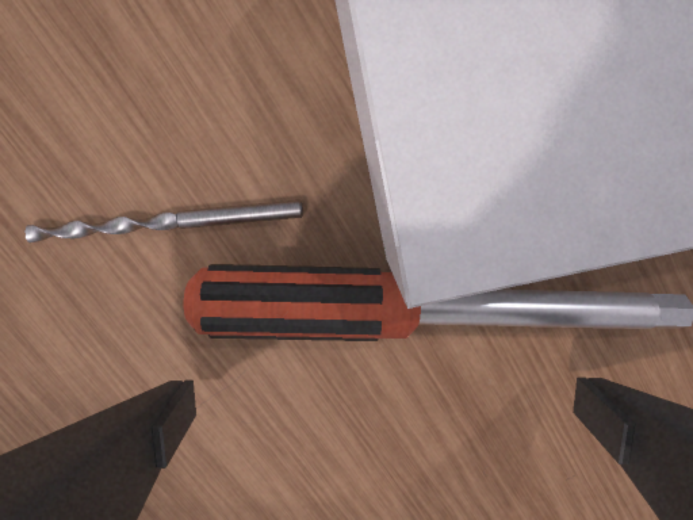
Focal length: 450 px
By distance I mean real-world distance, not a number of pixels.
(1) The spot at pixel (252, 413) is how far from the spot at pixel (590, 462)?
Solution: approximately 0.108m
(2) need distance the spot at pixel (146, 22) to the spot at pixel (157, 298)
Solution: approximately 0.07m
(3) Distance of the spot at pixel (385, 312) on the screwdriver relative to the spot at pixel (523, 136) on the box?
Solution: approximately 0.051m
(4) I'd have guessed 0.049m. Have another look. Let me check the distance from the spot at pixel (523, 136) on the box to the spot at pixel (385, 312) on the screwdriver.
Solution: approximately 0.051m
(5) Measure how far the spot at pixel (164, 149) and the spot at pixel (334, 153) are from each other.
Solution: approximately 0.044m
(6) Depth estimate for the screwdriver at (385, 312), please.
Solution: approximately 0.109m
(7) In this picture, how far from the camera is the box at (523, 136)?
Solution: approximately 0.078m
